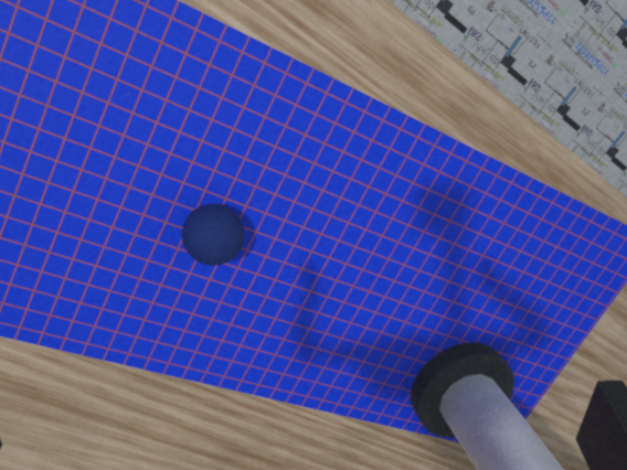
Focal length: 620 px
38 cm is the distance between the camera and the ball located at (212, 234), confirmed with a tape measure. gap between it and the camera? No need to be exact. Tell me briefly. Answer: 38 cm from the camera.
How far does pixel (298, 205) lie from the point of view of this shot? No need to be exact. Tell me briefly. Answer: Depth: 43 cm.
